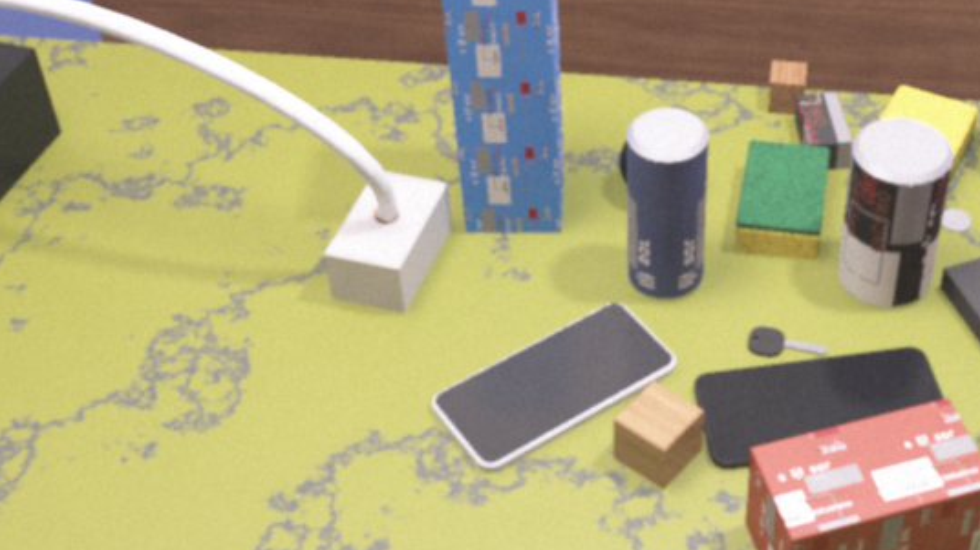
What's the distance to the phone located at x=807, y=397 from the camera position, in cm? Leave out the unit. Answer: 98
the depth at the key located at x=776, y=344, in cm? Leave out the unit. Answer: 102
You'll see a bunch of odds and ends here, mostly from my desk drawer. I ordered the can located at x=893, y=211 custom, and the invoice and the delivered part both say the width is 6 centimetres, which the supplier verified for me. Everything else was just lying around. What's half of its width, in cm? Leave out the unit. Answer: 3
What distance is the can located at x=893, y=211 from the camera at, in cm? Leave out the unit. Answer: 92
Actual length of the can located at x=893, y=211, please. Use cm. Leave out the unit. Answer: 12
